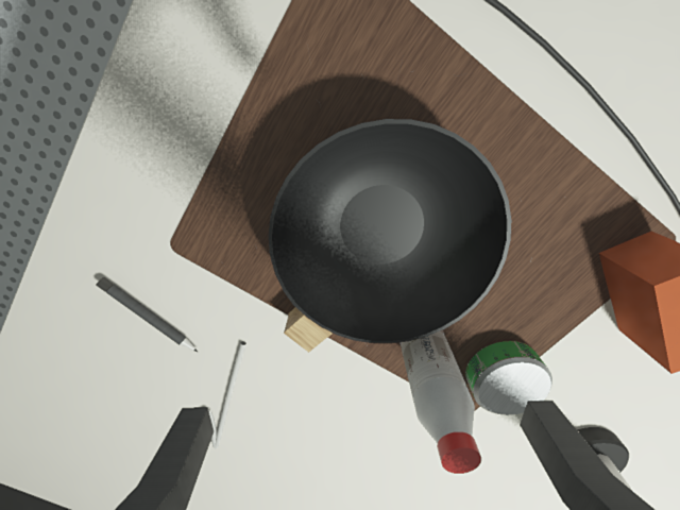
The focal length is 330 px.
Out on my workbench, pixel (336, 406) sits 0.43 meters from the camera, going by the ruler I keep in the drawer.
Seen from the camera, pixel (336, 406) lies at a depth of 0.43 meters.
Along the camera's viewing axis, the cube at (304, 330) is 0.337 meters out.
